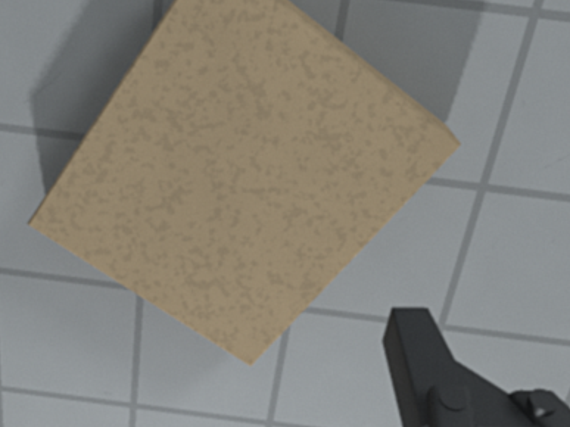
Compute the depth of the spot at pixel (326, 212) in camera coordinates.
20.9 centimeters
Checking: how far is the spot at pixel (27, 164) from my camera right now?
22.3 centimeters
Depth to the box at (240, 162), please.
20.2 centimeters
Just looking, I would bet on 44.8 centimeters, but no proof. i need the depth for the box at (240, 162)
20.2 centimeters
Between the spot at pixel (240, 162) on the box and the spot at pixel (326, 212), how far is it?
3.1 centimeters
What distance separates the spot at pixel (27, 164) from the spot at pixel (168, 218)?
5.6 centimeters
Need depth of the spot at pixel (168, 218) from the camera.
20.9 centimeters
